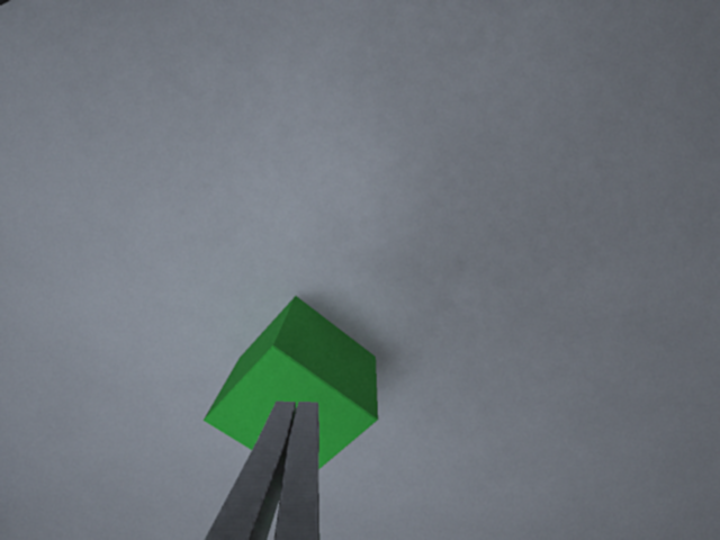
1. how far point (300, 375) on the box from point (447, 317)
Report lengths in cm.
11.2 cm
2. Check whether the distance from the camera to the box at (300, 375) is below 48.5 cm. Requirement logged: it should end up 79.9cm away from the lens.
yes
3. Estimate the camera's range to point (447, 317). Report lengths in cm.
24.4 cm
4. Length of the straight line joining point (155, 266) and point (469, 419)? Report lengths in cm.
26.3 cm
